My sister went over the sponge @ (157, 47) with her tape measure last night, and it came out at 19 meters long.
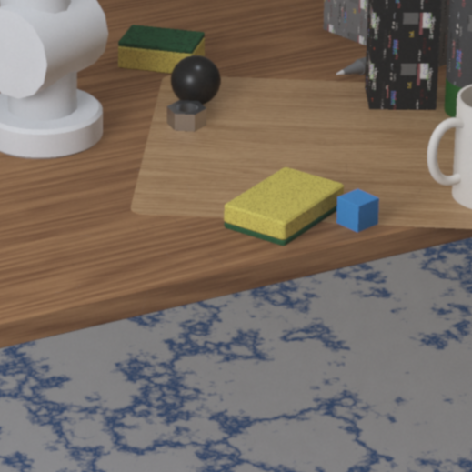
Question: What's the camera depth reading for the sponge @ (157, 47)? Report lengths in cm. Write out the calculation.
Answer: 19 meters can't be right, so I'll go by the picture.
Real span ≈ 10.0 cm
Edge pixels: (119, 45), (204, 54)
Apparent span = √((204 - 119)² + (54 - 45)²) = 85 px
Focal length ≈ 2430 px
Depth = focal length × real span / apparent span = 2430 × 10.0 / 85 = 285.9 cm
